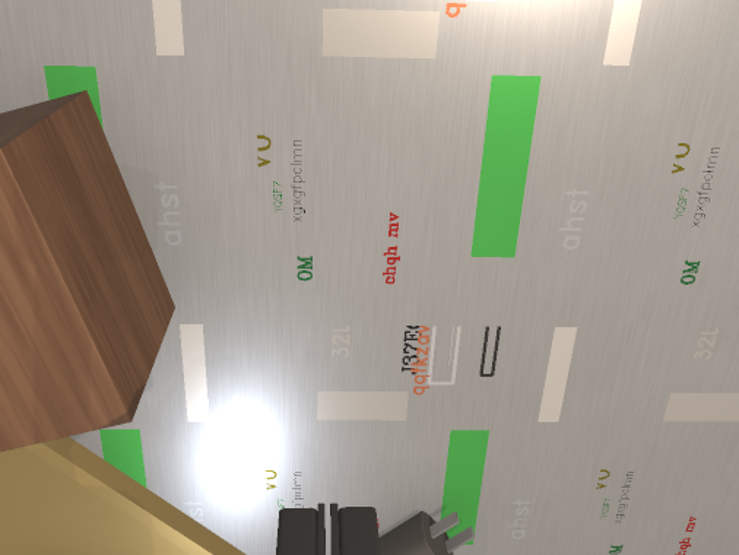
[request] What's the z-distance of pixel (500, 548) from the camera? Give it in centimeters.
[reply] about 36.3 centimetres
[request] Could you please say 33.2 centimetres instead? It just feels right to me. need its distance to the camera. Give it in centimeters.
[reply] about 36.3 centimetres
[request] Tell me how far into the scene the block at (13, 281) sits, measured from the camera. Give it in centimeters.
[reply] about 19.7 centimetres
